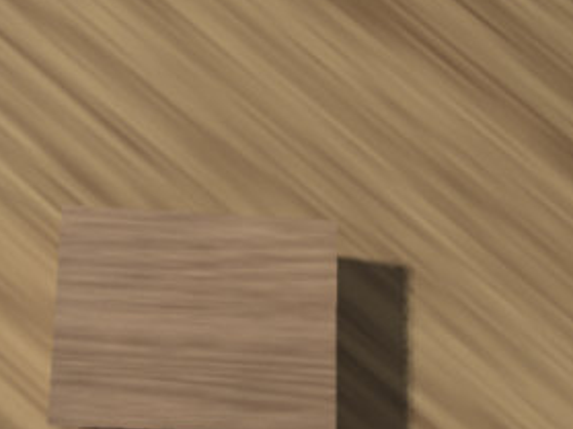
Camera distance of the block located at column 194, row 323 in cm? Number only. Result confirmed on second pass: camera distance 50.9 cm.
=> 50.9
